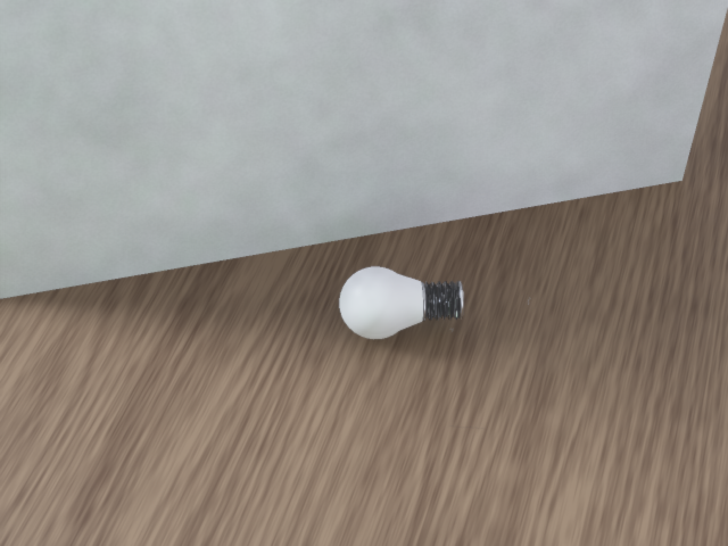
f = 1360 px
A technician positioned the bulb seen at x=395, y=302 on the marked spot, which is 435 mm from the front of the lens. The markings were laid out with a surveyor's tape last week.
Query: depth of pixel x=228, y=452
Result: 417 mm.
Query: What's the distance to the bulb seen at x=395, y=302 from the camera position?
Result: 435 mm.
